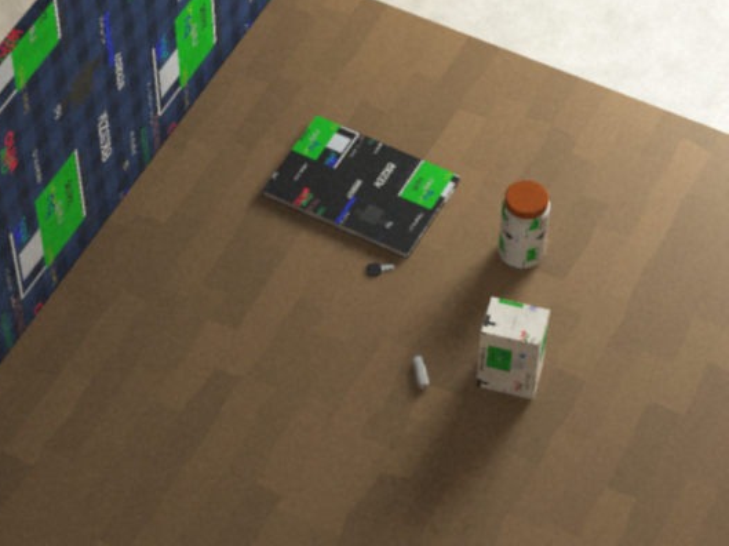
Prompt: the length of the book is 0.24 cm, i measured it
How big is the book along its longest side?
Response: 0.24 cm can't be right. It looks like about 0.24 meters.

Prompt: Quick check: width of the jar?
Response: 0.06 meters

